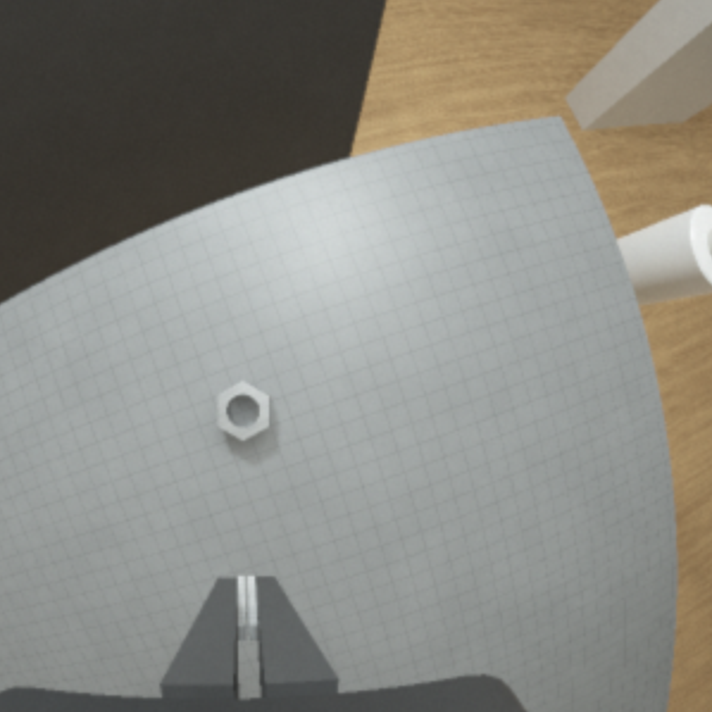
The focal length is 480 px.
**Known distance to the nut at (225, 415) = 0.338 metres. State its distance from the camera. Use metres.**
0.338 metres

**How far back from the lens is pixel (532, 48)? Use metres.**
1.354 metres

